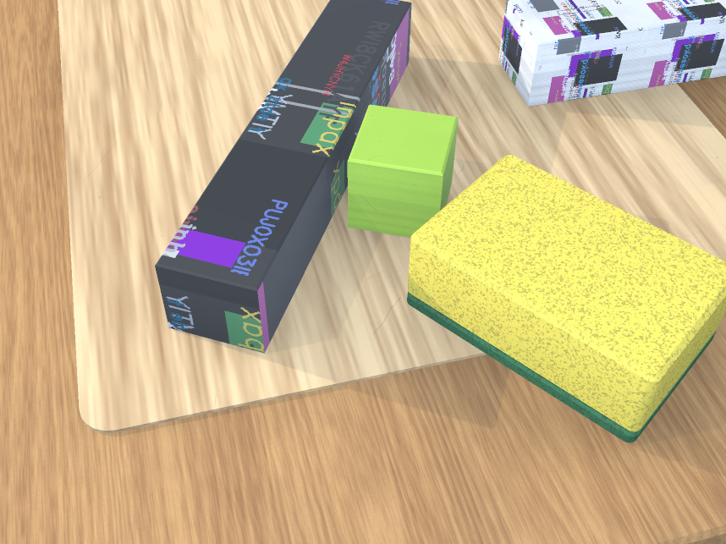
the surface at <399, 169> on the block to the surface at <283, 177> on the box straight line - 47 millimeters
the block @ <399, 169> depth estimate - 365 millimeters
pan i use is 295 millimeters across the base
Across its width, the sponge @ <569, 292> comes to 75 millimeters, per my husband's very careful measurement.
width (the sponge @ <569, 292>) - 75 millimeters
